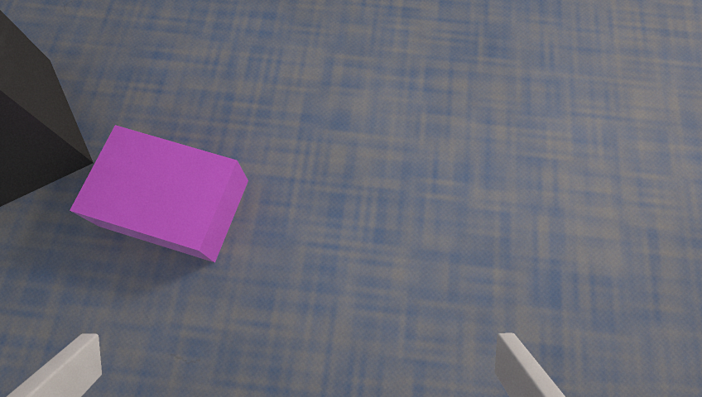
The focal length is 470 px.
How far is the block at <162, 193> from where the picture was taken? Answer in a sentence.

The distance between the lens and the block at <162, 193> is 183 millimeters.

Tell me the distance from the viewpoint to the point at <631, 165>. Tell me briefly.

The camera depth at the point at <631, 165> is 213 millimeters.

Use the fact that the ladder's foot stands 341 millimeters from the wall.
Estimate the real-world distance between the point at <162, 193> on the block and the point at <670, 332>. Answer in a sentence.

The distance from the point at <162, 193> on the block to the point at <670, 332> is 211 millimeters.

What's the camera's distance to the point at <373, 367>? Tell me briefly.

The camera depth at the point at <373, 367> is 184 millimeters.

